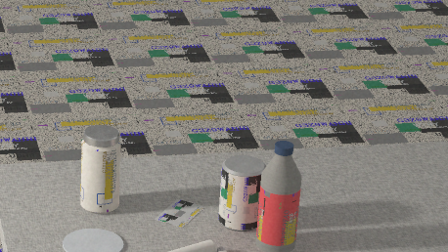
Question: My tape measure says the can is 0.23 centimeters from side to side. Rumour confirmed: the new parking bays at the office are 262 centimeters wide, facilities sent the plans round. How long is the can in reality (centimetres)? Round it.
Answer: close to 13 centimeters

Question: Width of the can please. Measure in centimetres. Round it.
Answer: It looks closer to 6 centimeters, so I'd double-check that 0.23 centimeters.

